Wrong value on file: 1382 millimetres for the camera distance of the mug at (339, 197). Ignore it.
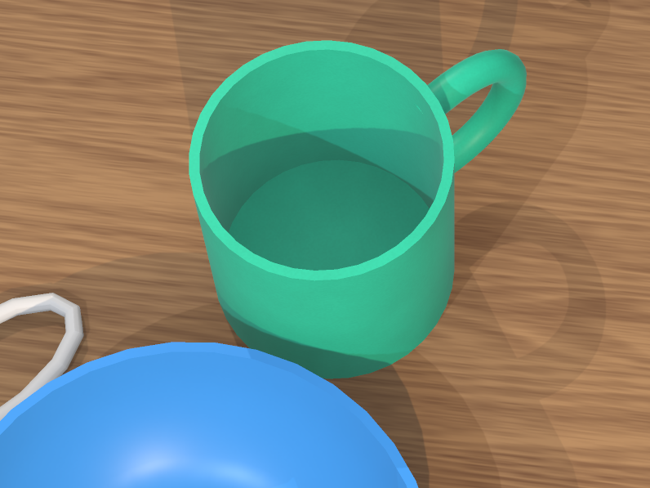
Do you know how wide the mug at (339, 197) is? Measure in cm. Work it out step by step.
Distance from the camera ~ 67.9 cm
Edges: (193, 132), (454, 228)
Span in the image = sqrt((454 - 193)**2 + (228 - 132)**2) = 278 px
Focal length ~ 2380 px
Actual span = distance from the camera * span in the image / focal length = 67.9 * 278 / 2380 = 7.9 cm
